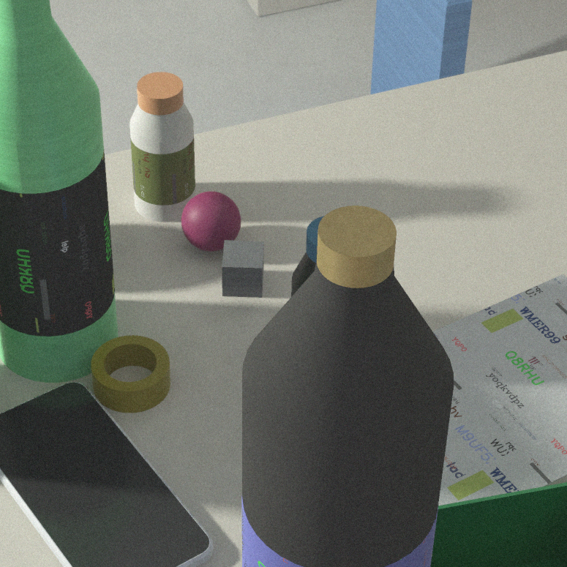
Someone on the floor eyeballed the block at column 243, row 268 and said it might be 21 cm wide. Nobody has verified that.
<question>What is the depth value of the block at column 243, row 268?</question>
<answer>Roughly 101.2 cm.</answer>
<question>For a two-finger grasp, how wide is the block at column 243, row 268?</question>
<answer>Probably around 2.6 cm.</answer>
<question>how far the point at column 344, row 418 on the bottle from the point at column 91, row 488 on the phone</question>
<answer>It comes to 31.5 cm.</answer>
